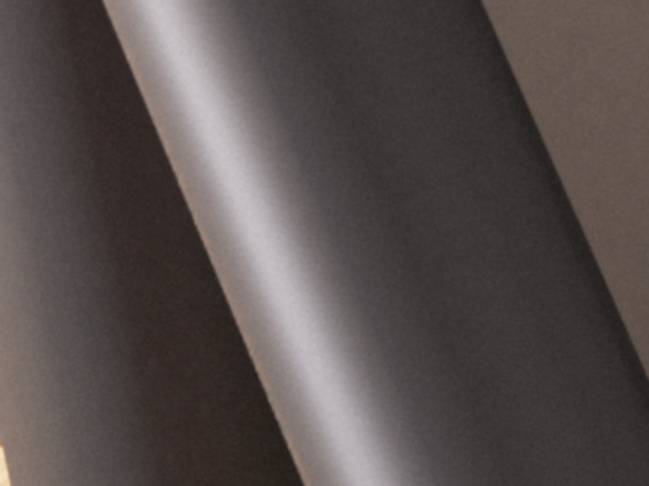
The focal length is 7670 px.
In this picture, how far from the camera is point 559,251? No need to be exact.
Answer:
About 1.12 meters
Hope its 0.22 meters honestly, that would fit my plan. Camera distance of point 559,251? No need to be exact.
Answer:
About 1.12 meters
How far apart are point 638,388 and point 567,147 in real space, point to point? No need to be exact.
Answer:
About 0.5 meters
